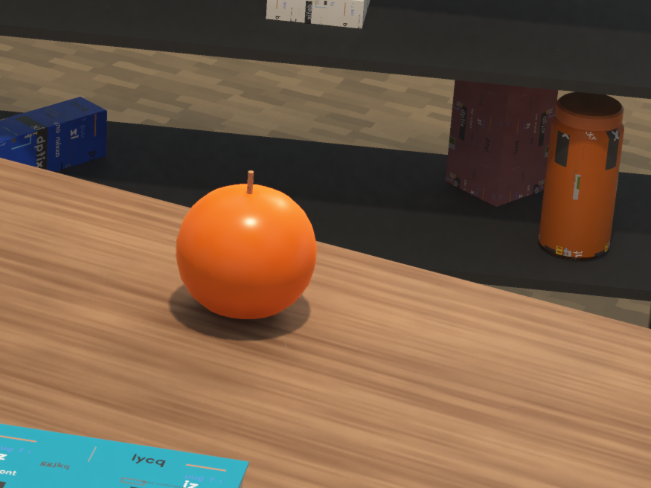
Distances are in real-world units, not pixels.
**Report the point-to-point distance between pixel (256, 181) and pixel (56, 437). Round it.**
144 centimetres

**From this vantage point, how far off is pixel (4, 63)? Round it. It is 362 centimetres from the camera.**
362 centimetres

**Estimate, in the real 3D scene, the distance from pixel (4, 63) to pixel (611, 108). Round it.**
155 centimetres

